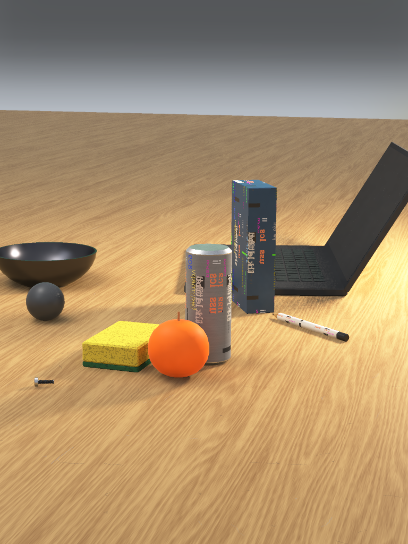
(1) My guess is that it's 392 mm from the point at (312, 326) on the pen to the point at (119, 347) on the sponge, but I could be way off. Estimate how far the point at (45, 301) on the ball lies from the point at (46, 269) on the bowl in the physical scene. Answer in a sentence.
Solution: As the crow flies, the point at (46, 269) on the bowl to the point at (45, 301) on the ball is 180 mm.
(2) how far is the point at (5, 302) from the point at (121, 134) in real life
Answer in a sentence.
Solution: Measured point to point, the point at (121, 134) and the point at (5, 302) are 3079 mm apart.
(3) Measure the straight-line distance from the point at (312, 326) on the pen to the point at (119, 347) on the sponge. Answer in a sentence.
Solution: Going straight from the point at (312, 326) on the pen to the point at (119, 347) on the sponge covers 295 mm.
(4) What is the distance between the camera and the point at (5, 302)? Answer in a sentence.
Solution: Seen from the camera, the point at (5, 302) lies at a depth of 1537 mm.
